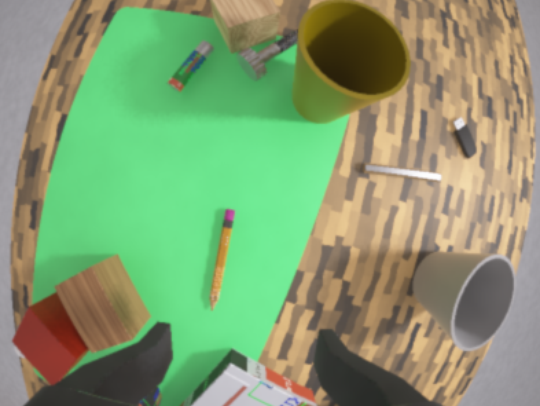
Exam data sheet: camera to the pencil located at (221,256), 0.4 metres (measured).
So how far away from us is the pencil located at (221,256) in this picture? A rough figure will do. 0.4 metres, as you mentioned.
